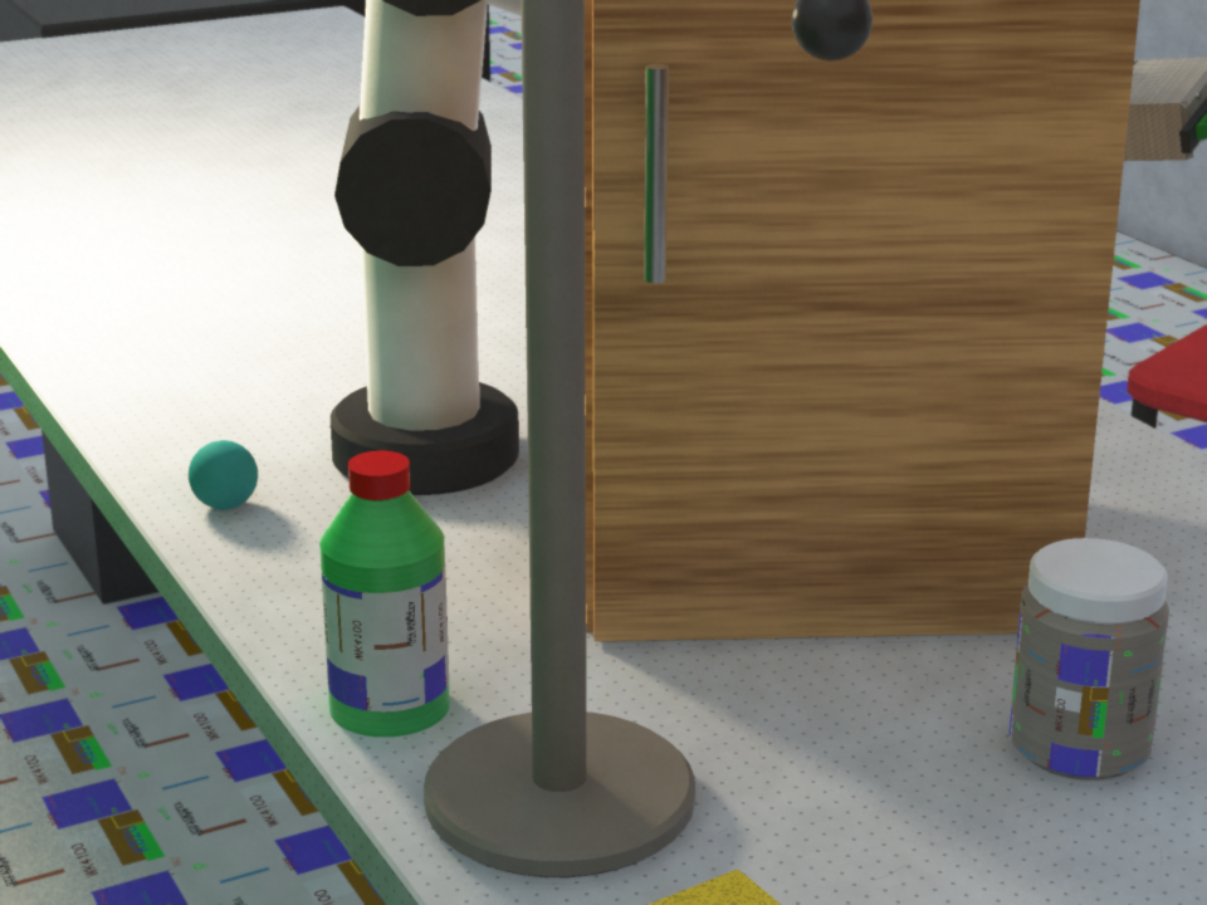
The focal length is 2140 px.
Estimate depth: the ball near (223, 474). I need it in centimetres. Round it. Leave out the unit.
130
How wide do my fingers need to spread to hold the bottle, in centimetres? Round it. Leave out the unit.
6
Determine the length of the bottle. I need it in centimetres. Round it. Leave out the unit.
14
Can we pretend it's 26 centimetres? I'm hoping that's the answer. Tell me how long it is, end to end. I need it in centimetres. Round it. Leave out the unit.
14
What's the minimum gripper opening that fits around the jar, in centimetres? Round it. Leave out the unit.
7
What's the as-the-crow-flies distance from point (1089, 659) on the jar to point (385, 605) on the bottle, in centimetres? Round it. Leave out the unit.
34
